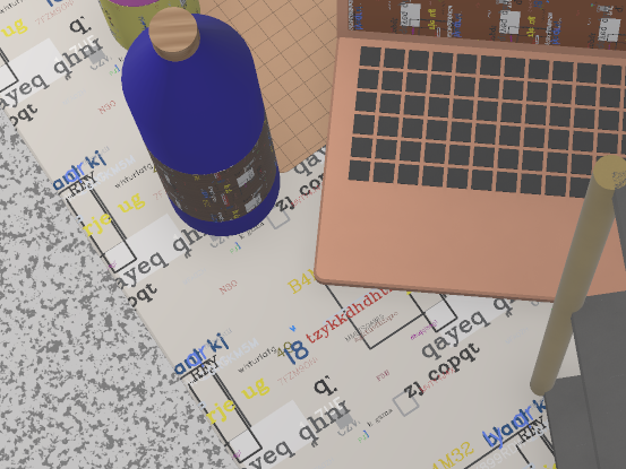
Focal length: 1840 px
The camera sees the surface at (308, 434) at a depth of 138 cm.
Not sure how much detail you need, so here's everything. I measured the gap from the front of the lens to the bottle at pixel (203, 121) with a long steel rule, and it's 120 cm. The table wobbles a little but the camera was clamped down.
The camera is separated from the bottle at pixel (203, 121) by 120 cm.
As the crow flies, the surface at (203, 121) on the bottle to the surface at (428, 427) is 33 cm.
